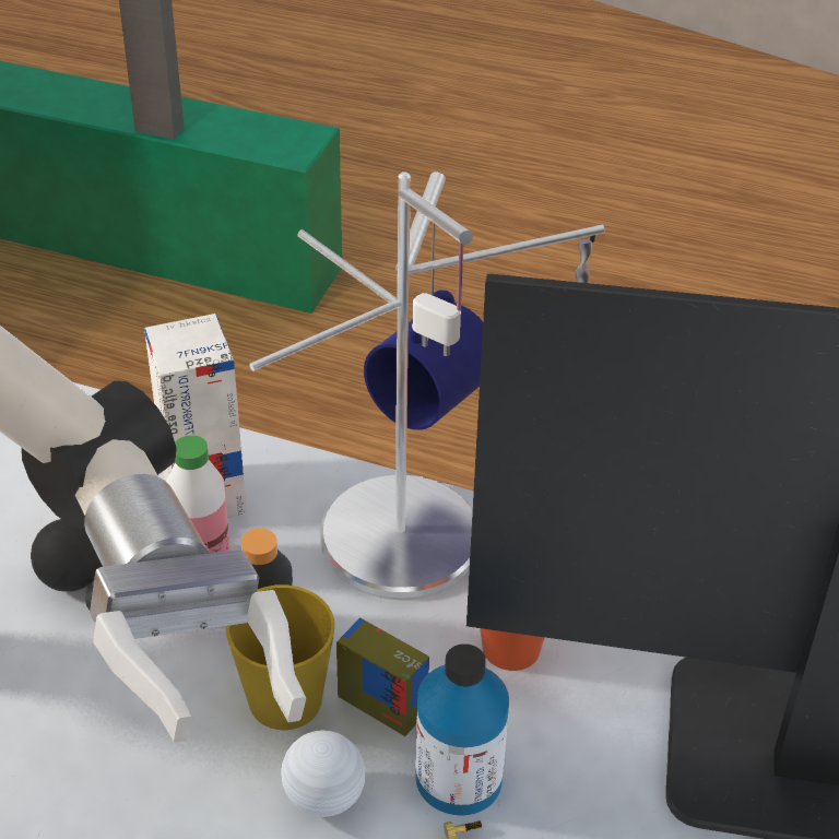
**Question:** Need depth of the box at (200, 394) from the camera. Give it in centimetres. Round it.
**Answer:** 139

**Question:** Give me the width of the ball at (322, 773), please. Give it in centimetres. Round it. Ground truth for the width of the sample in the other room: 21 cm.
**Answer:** 6

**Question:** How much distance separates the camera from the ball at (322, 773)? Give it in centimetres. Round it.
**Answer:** 121

